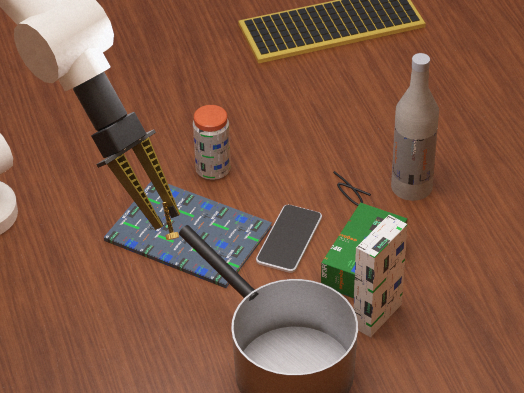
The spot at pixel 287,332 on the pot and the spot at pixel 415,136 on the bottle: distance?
Roughly 42 centimetres
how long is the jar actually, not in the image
Roughly 14 centimetres
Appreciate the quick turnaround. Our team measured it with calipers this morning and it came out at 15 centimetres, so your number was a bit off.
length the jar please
15 centimetres
